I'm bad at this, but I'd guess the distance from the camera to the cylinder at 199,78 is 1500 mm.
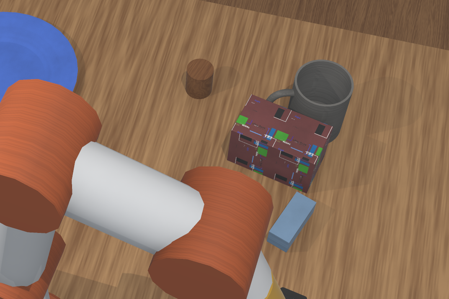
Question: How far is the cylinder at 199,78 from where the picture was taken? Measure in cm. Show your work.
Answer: Physical size ≈ 3.7 cm
Edges: (186, 77), (212, 80)
Size in the image = √((212 − 186)² + (80 − 77)²) = 26 px
Focal length ≈ 920 px
Distance from the camera = focal length × physical size / size in the image = 920 × 3.7 / 26 = 130.9 cm
